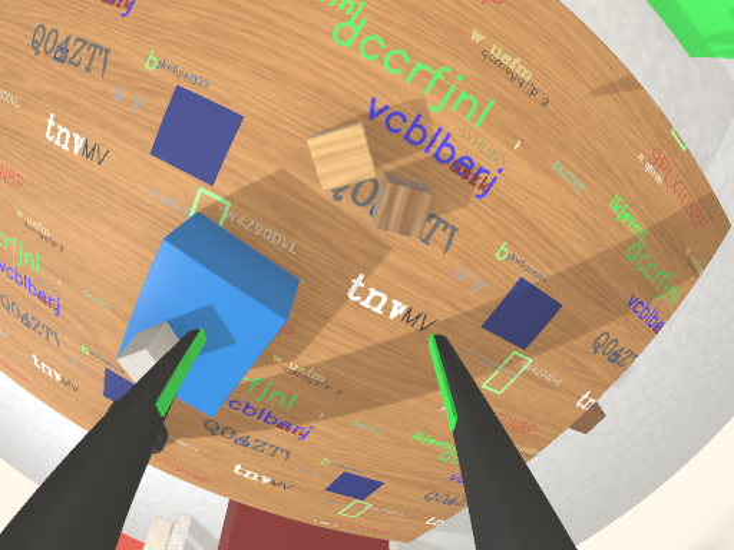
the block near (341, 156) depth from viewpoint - 22.2 cm.
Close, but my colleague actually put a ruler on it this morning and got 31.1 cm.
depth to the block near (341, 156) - 31.1 cm.
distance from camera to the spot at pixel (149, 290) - 32.5 cm.
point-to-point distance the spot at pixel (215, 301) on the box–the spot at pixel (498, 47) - 38.4 cm.
